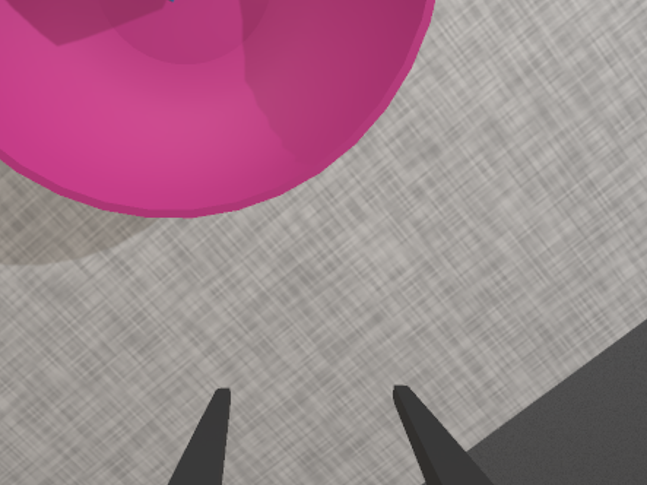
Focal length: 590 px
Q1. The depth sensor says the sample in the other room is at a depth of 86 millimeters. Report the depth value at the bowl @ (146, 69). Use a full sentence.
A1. Relative to the camera, the bowl @ (146, 69) sits at a depth of 232 millimeters.

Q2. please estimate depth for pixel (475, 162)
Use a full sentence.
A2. The distance between the lens and pixel (475, 162) is 264 millimeters.

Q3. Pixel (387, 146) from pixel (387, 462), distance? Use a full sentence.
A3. A straight line from pixel (387, 146) to pixel (387, 462) would be 156 millimeters long.

